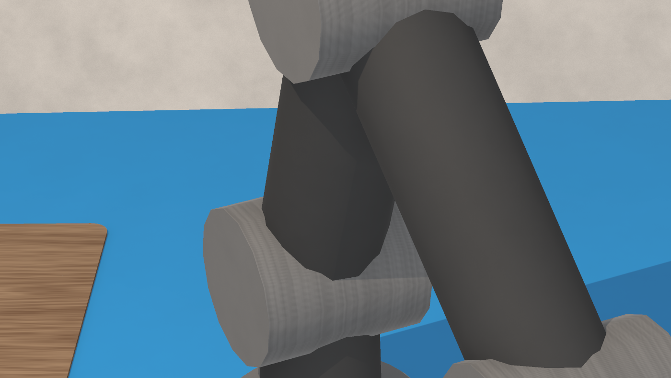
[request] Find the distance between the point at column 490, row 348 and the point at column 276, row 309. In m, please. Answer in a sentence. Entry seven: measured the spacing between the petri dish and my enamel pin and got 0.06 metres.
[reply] As the crow flies, the point at column 490, row 348 to the point at column 276, row 309 is 0.2 metres.
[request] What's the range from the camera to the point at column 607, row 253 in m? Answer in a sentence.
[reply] The z-distance from the camera to the point at column 607, row 253 is 1.93 metres.
